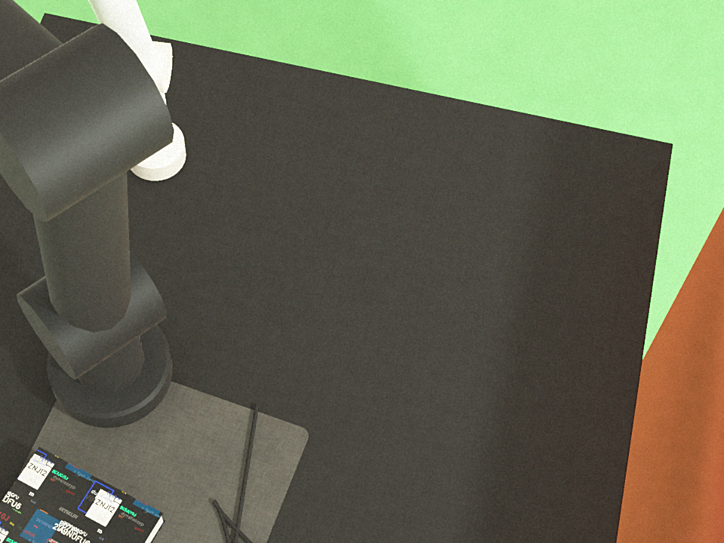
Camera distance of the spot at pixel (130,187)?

162.6 cm

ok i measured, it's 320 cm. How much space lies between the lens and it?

320 cm

